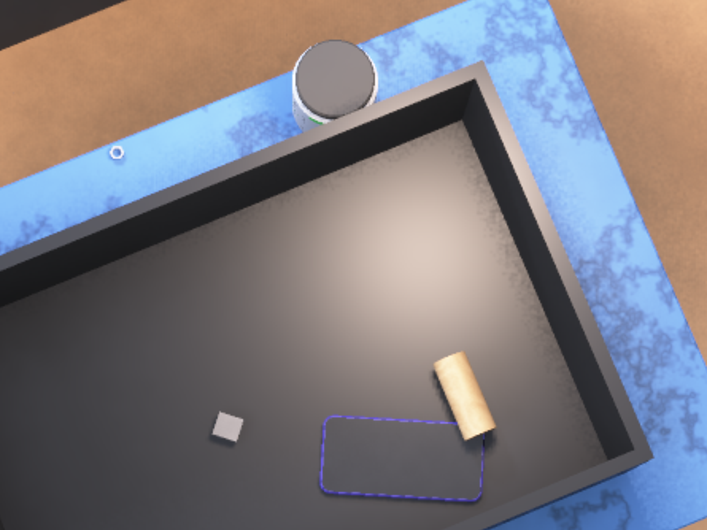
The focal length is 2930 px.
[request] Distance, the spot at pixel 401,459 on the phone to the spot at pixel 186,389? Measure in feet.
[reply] around 0.7 ft
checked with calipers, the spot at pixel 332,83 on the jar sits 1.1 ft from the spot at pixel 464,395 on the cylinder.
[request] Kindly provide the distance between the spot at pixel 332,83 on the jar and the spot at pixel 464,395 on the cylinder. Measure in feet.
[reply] 1.1 ft
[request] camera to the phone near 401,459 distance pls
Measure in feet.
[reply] around 9.5 ft
